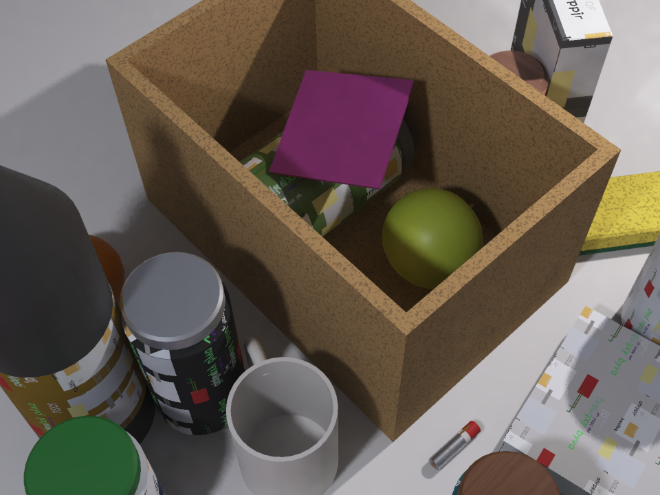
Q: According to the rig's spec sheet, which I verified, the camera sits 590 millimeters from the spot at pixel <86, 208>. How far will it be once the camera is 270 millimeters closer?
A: 320 millimeters
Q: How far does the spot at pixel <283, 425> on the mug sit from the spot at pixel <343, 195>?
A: 134 millimeters
